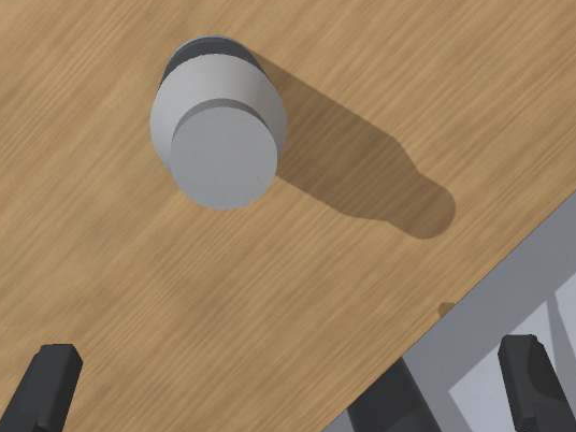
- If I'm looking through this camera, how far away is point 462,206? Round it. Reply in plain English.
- 34 centimetres from the camera.
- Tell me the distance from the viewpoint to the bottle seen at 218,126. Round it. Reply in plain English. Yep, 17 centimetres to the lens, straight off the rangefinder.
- 17 centimetres from the camera.
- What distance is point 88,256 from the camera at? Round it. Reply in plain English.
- 32 centimetres.
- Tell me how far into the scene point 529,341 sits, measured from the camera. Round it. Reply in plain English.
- Depth: 11 centimetres.
